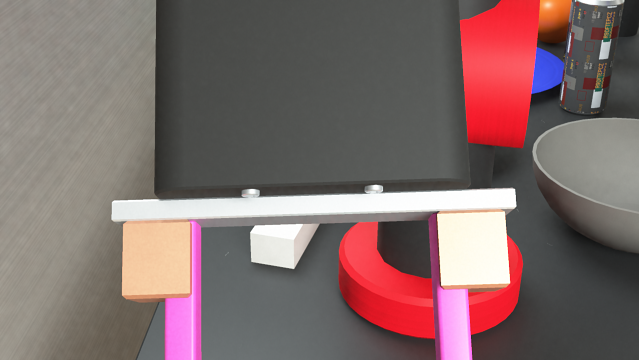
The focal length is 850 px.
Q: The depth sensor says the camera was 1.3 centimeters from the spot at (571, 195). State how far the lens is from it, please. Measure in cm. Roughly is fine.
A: About 68 centimeters, going by the photo. Is 1.3 centimeters a typo?
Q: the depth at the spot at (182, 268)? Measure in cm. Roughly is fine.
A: 24 centimeters.
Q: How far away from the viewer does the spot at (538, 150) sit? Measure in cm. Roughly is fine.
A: 76 centimeters.
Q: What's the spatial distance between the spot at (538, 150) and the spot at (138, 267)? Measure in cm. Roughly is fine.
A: 58 centimeters.
